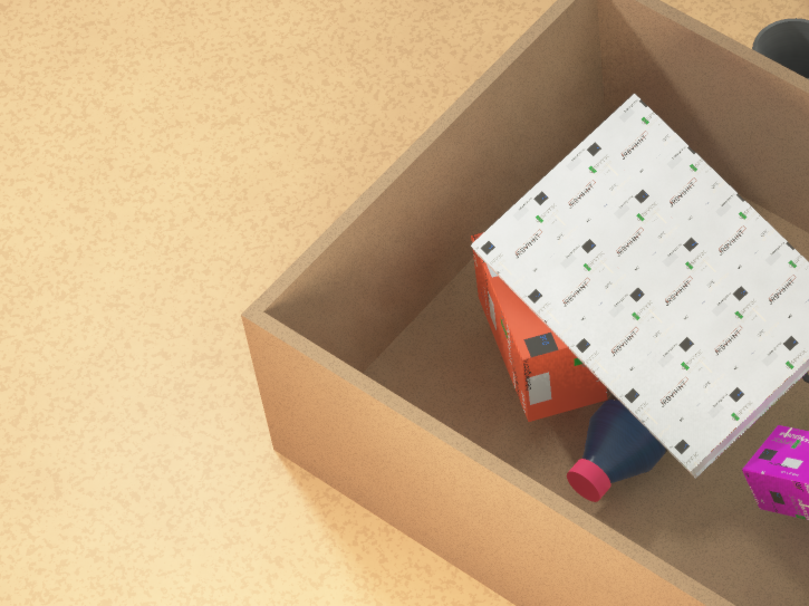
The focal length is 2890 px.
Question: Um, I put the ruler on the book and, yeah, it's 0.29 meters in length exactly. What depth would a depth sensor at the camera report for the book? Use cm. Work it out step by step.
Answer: Real size = 29.0 cm, as given
Opposite edges: (555, 167), (779, 397)
Apparent size = √((779 - 555)² + (397 - 167)²) = 321 px
Distance = focal length · real size / apparent size = 2890 · 29.0 / 321 = 261.1 cm
